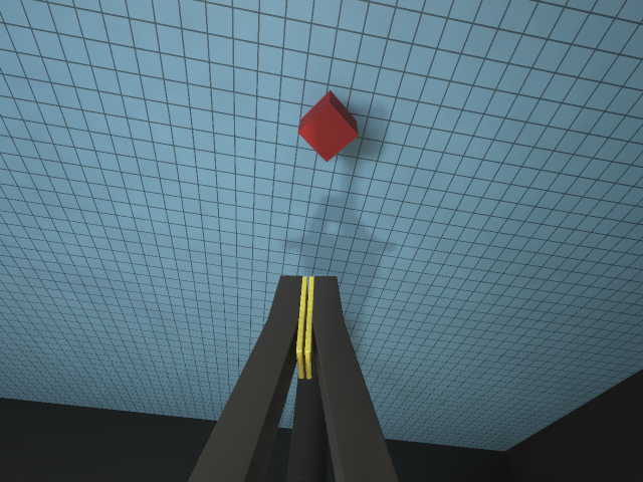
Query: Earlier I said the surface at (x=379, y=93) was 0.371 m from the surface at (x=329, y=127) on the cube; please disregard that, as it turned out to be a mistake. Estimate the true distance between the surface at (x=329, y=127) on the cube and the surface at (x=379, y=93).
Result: The 3D distance between the surface at (x=329, y=127) on the cube and the surface at (x=379, y=93) comes to 0.057 m.
